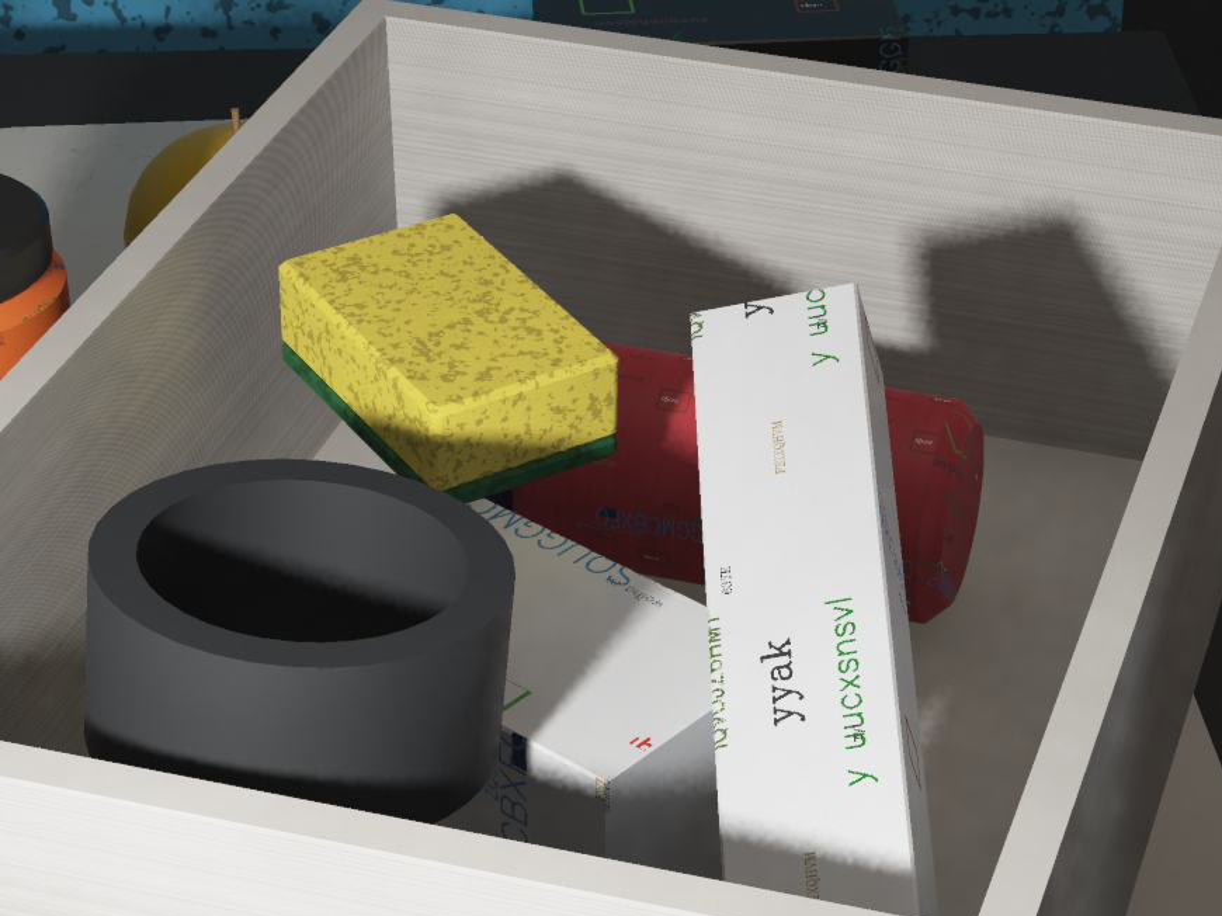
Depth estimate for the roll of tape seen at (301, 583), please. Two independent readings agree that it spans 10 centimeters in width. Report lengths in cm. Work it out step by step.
Real span ~ 10.0 cm (given)
Opposite edges: (87, 585), (506, 667)
Span in the image = sqrt((506 - 87)**2 + (667 - 585)**2) = 427 px
Focal length ~ 3250 px
Depth = focal length * real span / span in the image = 3250 * 10.0 / 427 = 76.1 cm
